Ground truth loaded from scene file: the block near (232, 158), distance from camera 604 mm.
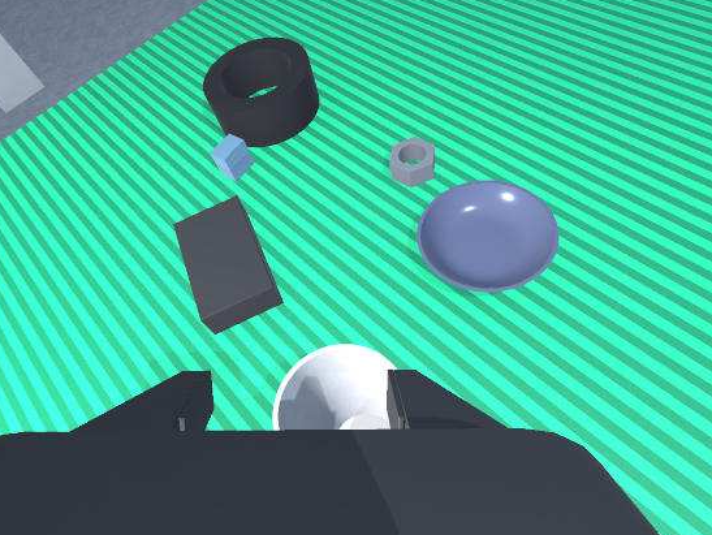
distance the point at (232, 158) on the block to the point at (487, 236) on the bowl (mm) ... 323
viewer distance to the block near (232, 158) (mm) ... 604
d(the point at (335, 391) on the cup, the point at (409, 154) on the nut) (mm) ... 318
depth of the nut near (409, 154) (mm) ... 588
